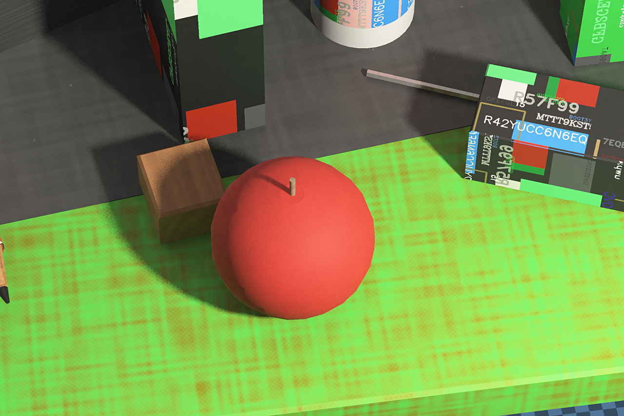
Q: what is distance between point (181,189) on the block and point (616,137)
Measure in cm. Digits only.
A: 19.9
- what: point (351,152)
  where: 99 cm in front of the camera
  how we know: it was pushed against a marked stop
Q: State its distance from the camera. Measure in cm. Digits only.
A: 99
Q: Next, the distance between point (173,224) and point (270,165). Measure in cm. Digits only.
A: 6.4
